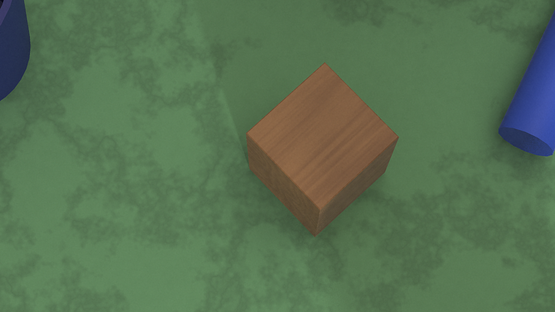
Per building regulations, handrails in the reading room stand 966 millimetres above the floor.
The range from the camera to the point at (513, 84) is 519 millimetres.
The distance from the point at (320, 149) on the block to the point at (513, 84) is 116 millimetres.
